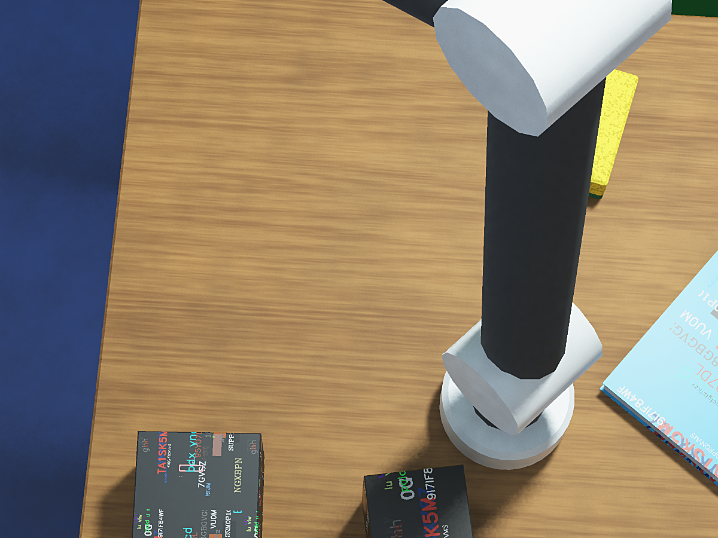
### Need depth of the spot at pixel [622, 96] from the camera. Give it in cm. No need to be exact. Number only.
126

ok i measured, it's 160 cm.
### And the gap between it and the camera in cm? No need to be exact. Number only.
160

